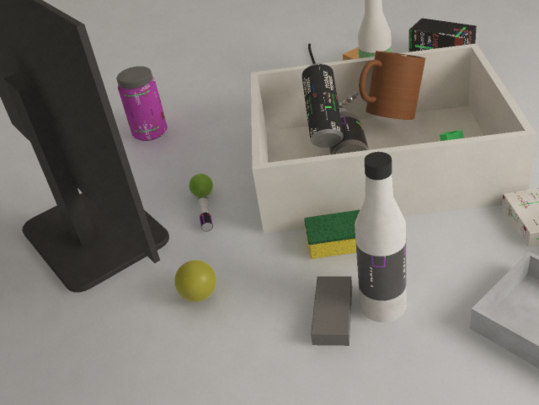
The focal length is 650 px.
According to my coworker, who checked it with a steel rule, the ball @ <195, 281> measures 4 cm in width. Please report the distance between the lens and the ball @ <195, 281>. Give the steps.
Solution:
Actual span ≈ 4.0 cm, as given
Opposite edges: (174, 280), (216, 280)
Span in the image = 216 − 174 = 42 px
Depth = focal length × actual span / span in the image = 650 × 4.0 / 42 = 61.9 cm
